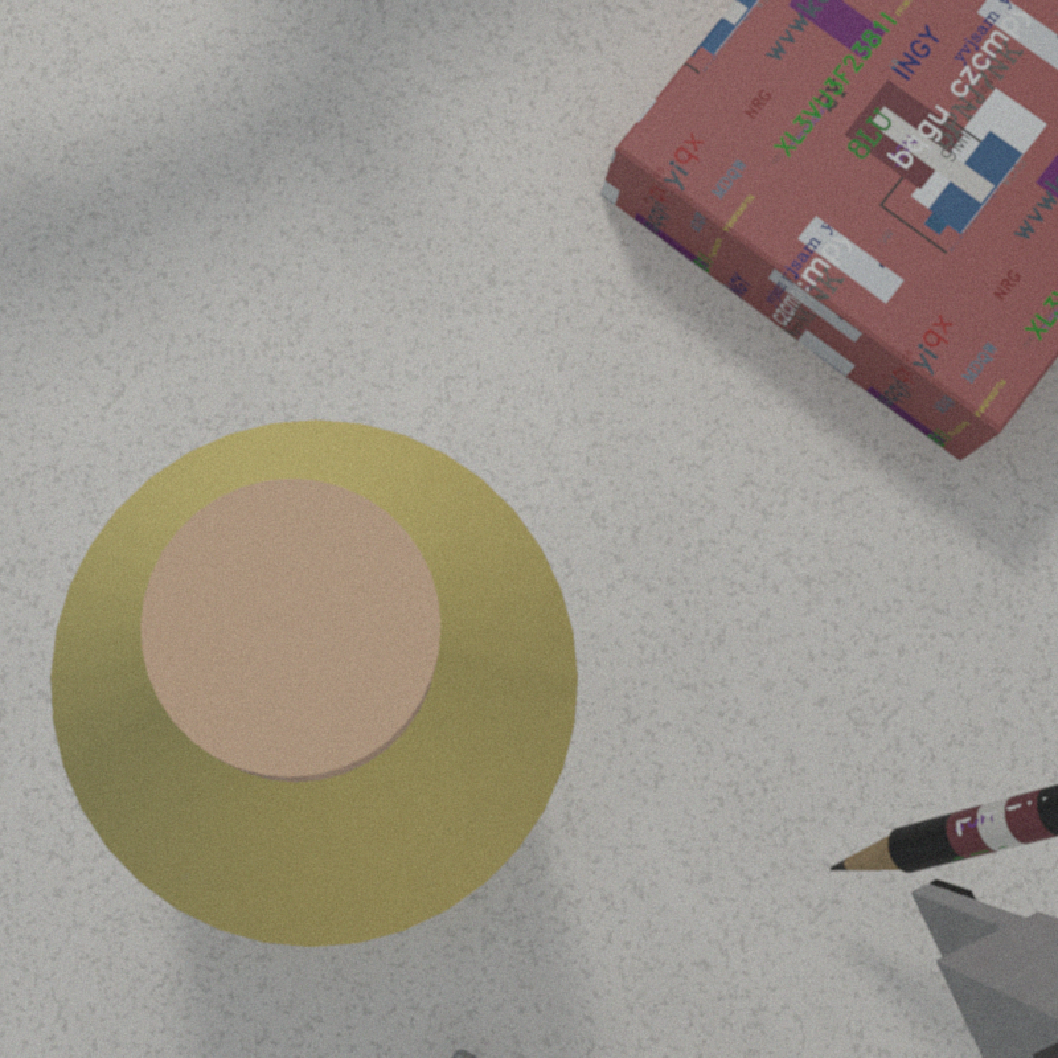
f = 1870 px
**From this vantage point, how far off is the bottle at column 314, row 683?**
Around 18.6 centimeters.

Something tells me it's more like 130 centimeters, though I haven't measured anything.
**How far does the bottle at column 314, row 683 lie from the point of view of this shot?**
18.6 centimeters from the camera.

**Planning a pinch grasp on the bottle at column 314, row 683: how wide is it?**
Probably around 6.6 centimeters.

